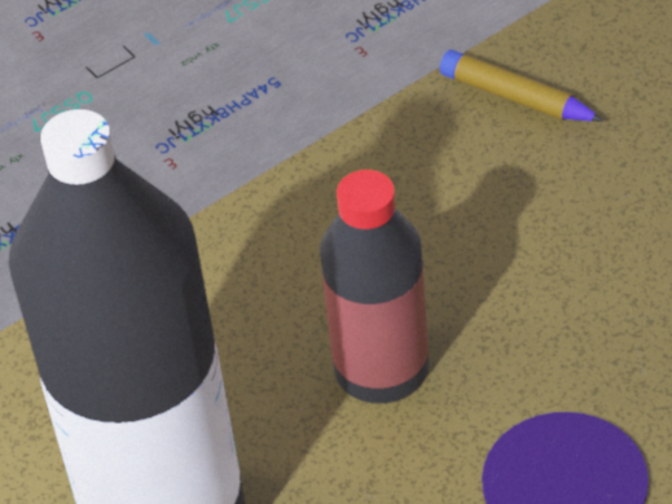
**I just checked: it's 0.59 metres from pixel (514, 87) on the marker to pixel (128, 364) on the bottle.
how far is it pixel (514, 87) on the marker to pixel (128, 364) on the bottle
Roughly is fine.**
0.59 metres

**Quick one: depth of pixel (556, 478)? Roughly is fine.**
approx. 1.64 metres

